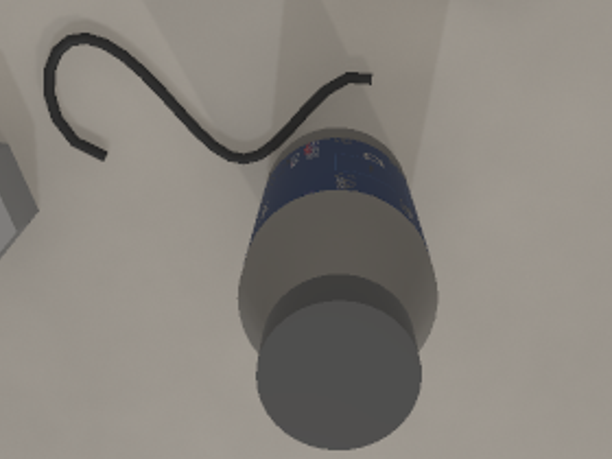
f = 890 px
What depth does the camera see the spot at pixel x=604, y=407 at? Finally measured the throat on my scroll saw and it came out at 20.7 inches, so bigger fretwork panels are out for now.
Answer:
11.5 inches
